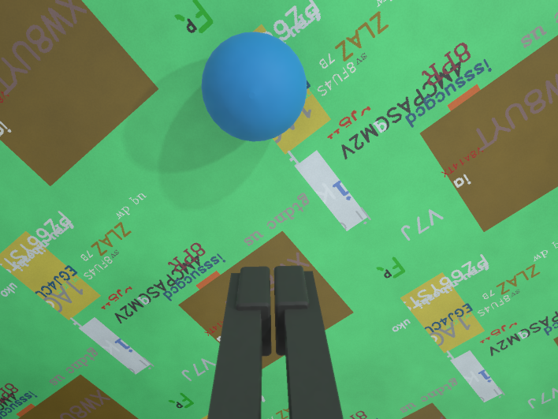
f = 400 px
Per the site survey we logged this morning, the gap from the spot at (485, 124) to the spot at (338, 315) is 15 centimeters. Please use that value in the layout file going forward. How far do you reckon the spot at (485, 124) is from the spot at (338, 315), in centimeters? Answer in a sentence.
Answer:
A string stretched from the spot at (485, 124) to the spot at (338, 315) would measure 15 centimeters.
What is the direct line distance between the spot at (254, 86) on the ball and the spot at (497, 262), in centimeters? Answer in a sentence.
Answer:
Taking depth into account, the spot at (254, 86) on the ball and the spot at (497, 262) are 19.7 centimeters apart.
